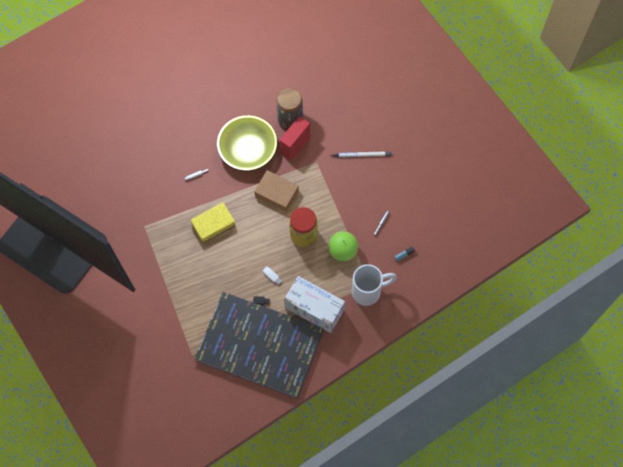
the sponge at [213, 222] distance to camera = 251 cm
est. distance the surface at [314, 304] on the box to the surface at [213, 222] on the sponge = 32 cm
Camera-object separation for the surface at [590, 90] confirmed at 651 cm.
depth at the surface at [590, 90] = 651 cm
